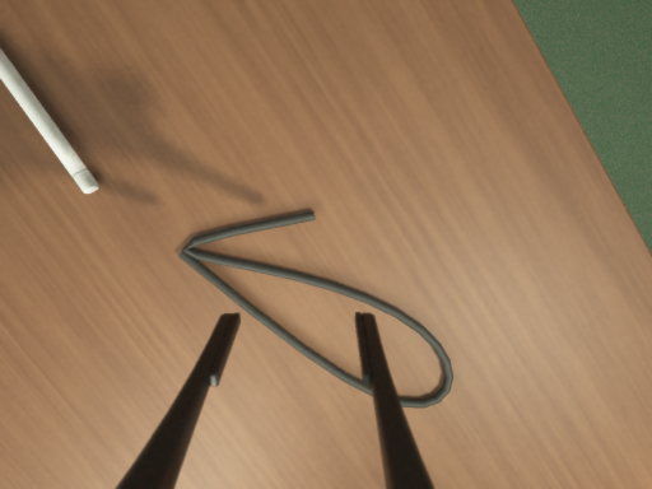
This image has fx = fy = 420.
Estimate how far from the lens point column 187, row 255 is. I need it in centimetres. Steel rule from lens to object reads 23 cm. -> Relative to the camera, point column 187, row 255 sits at a depth of 23 cm.
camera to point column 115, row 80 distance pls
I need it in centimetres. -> Measured from the camera, point column 115, row 80 is 21.9 cm away.
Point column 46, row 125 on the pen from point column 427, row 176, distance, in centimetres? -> From point column 46, row 125 on the pen to point column 427, row 176 it is 20.1 cm.
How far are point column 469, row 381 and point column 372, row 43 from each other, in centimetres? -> Between point column 469, row 381 and point column 372, row 43, the distance is 19.6 cm.
